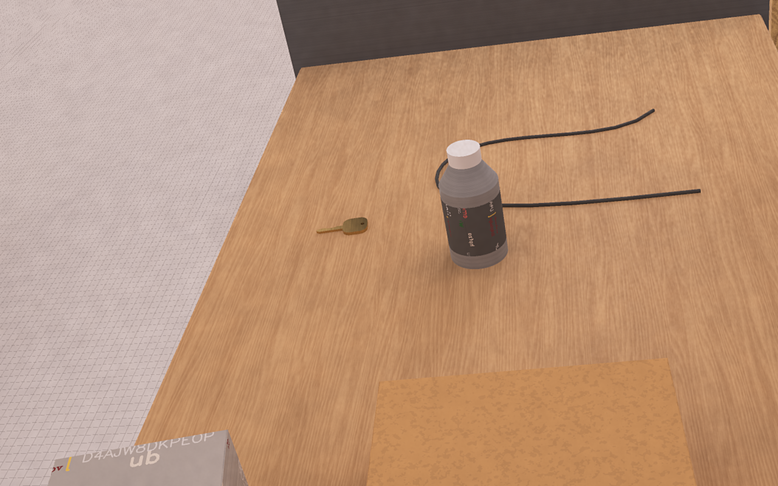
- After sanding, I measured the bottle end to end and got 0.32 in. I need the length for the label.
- I think there's been a mix-up: it looks like 4.8 in, not 0.32 in.
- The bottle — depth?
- 35.7 in.
